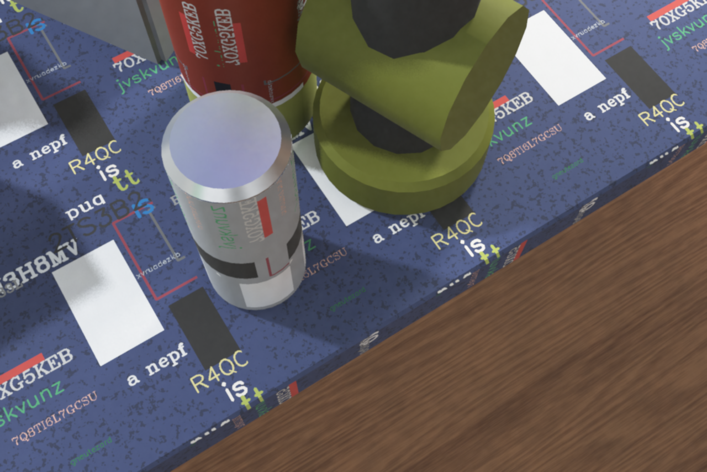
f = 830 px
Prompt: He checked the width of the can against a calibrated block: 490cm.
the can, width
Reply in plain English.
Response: About 5.1cm, going by the photo. Is 490cm a typo?

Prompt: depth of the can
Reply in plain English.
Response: 32.7cm.

